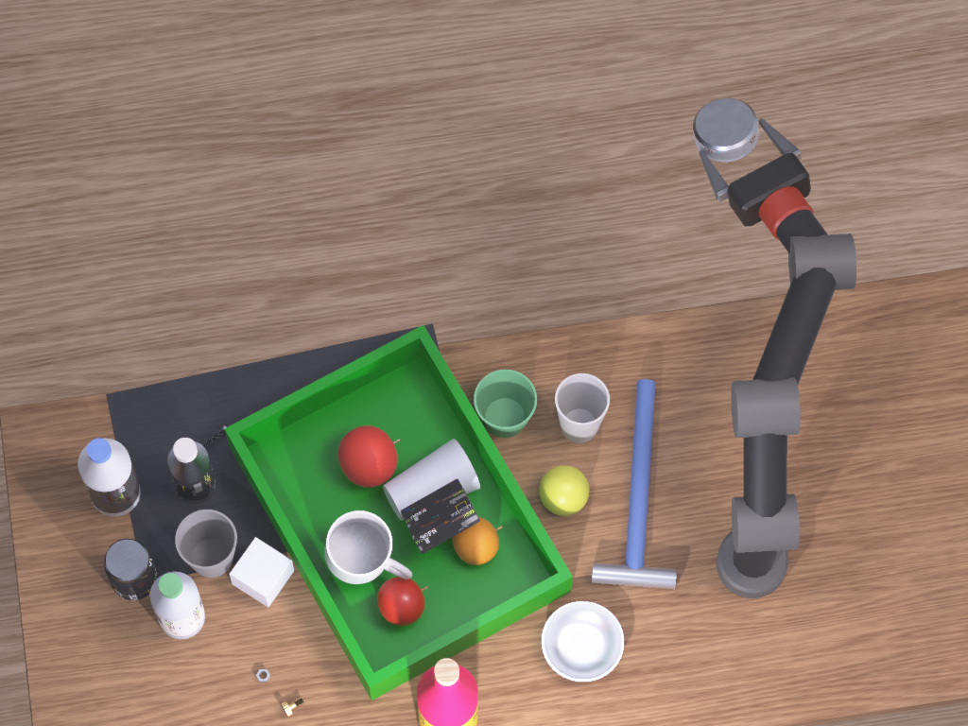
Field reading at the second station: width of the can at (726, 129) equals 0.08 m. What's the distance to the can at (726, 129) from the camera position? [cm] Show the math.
True size ≈ 8.0 cm (from the question)
Endpoints: (694, 134), (757, 126)
Size in pixels = √((757 - 694)² + (134 - 126)²) = 64 px
Focal length ≈ 2890 px
Distance from the camera = focal length · true size / size in pixels = 2890 · 8.0 / 64 = 361.2 cm
